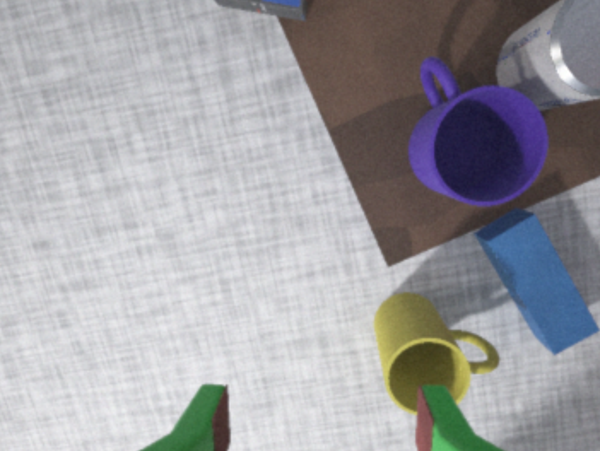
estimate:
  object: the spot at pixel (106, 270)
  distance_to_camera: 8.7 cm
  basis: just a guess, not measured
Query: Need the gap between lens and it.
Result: Roughly 45.2 cm.
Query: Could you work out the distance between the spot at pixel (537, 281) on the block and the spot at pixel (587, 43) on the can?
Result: Roughly 19.3 cm.
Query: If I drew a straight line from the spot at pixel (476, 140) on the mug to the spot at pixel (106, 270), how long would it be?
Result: Roughly 37.9 cm.
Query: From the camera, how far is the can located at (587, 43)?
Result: Roughly 27.8 cm.
